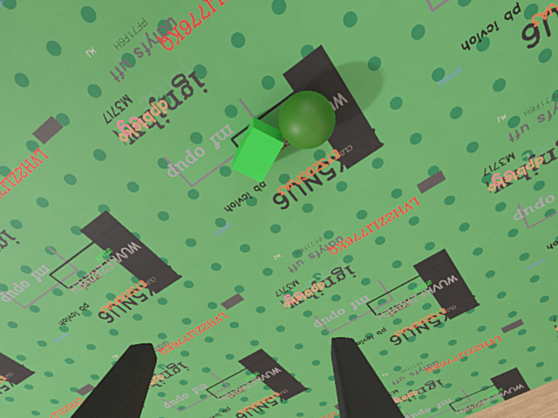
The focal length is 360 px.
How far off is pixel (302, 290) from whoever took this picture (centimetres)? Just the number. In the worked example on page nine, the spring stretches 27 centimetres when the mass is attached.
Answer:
35.4
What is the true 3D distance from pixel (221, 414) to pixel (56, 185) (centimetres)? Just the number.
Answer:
33.3
